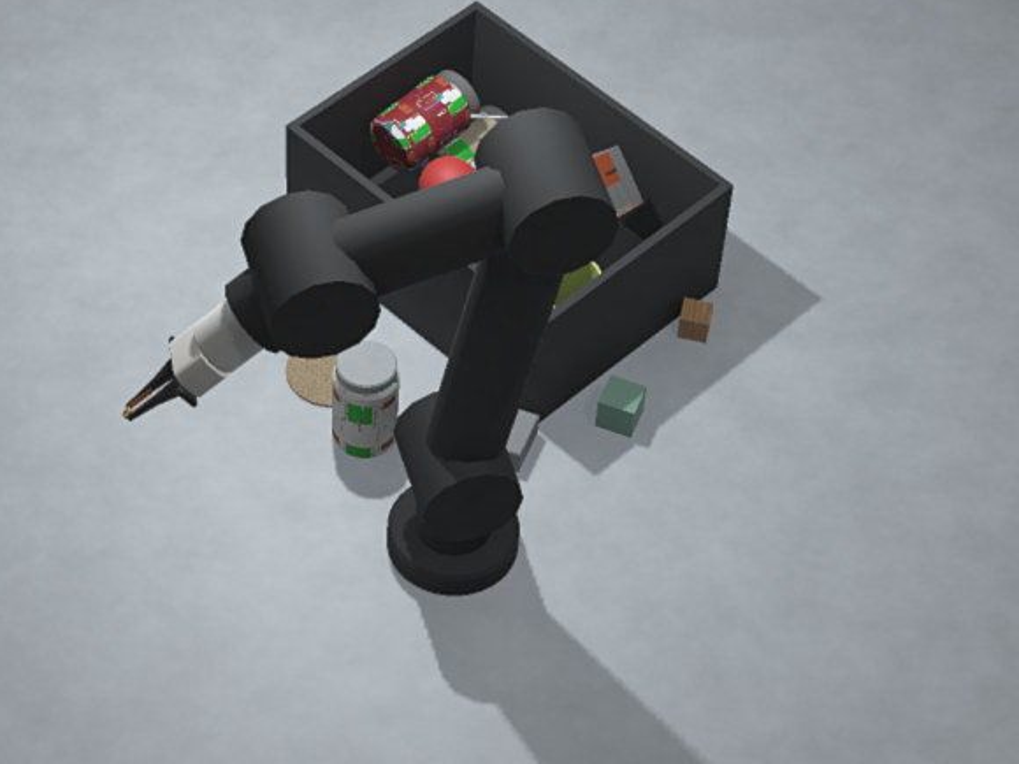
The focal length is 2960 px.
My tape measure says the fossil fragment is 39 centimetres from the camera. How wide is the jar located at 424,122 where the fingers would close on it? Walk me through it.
Distance from the camera ~ 334.5 cm
Endpoints: (406, 95), (444, 145)
Apparent span = sqrt((444 - 406)**2 + (145 - 95)**2) = 63 px
Actual span = distance from the camera * apparent span / focal length = 334.5 * 63 / 2960 = 7.1 cm
